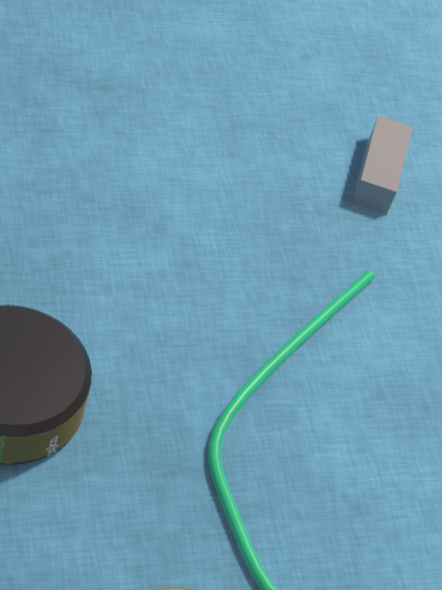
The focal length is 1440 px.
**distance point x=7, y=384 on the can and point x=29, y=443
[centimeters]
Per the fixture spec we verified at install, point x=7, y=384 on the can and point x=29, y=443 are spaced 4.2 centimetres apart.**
4.2

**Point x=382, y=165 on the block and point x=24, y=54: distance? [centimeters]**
31.7

